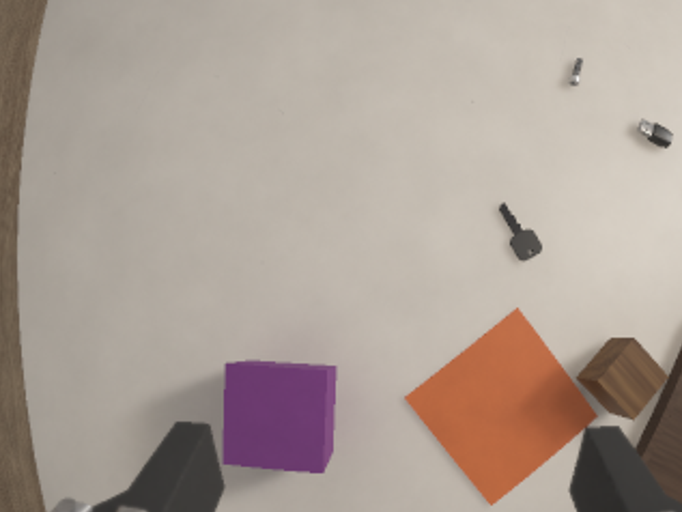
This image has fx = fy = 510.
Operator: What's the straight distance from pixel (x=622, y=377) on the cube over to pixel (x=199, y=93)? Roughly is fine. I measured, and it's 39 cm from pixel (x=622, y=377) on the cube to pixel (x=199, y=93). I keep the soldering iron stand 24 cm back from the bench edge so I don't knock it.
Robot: 39 cm
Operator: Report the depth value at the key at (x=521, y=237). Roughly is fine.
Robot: 35 cm
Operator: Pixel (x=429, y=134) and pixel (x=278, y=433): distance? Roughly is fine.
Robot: 24 cm
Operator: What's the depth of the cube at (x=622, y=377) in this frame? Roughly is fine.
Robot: 30 cm
